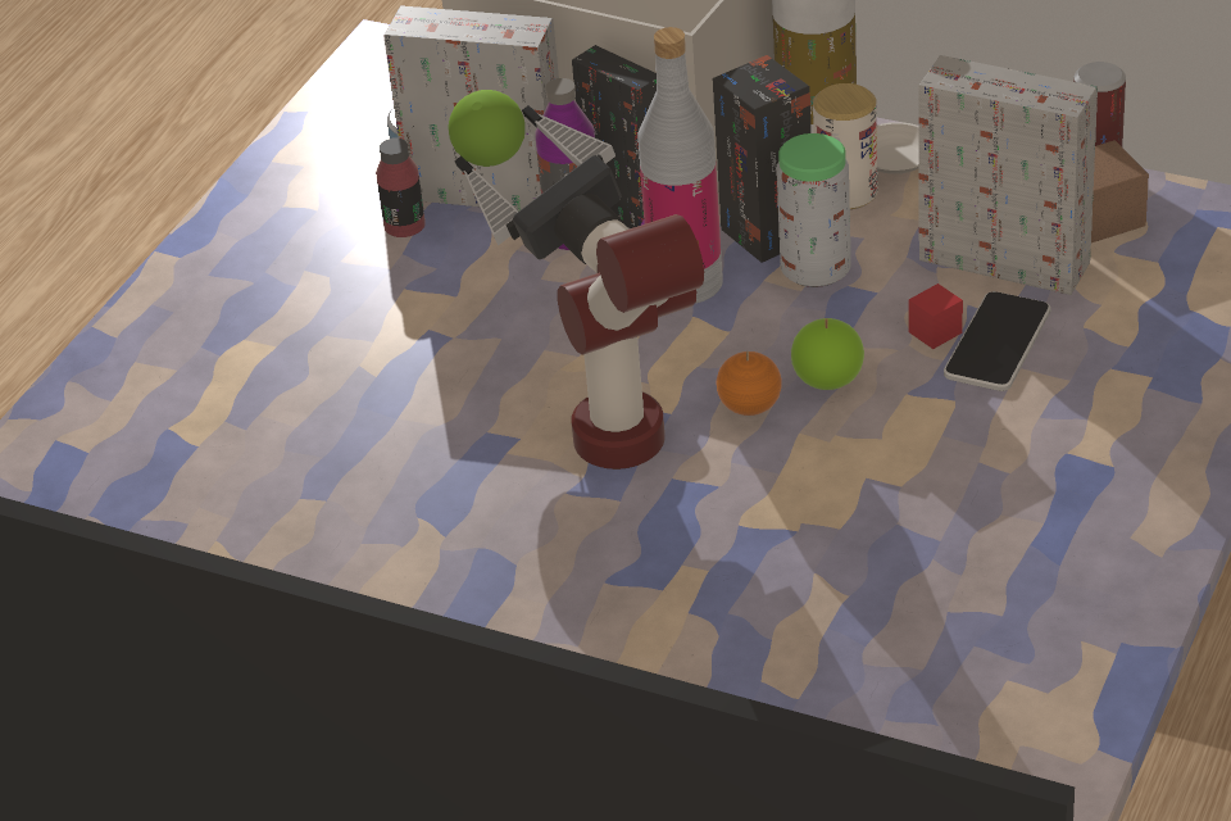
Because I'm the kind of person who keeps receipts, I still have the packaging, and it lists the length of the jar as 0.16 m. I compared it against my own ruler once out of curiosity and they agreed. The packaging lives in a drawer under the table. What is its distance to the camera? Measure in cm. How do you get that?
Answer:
Physical size ≈ 16.0 cm (from the question)
Endpoints: (812, 133), (815, 286)
Apparent size = √((815 − 812)² + (286 − 133)²) = 153 px
Focal length ≈ 2930 px
Depth = focal length × physical size / apparent size = 2930 × 16.0 / 153 = 306.4 cm
